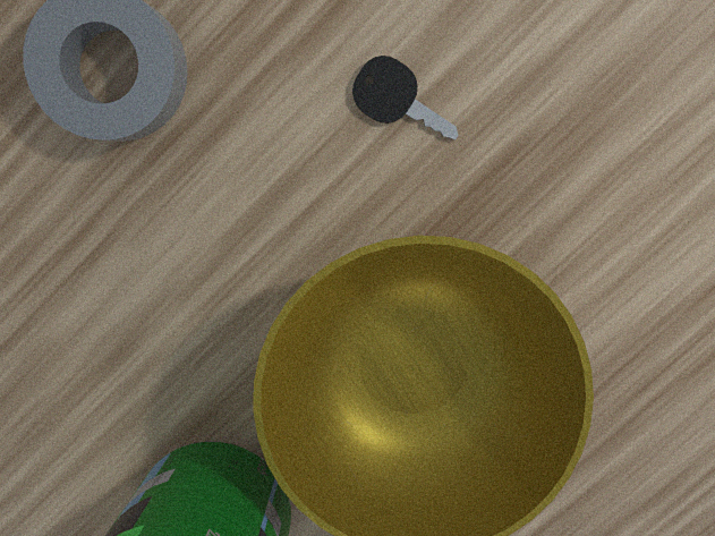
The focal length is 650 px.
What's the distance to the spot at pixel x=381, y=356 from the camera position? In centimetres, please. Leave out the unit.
30
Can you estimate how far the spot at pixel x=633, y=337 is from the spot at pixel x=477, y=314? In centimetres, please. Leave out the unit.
7.6
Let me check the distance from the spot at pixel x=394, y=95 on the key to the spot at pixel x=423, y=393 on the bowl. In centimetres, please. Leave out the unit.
13.6
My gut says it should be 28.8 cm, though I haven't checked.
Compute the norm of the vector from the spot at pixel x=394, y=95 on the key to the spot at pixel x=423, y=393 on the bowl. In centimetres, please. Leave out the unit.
13.6
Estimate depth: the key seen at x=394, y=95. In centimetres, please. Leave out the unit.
28
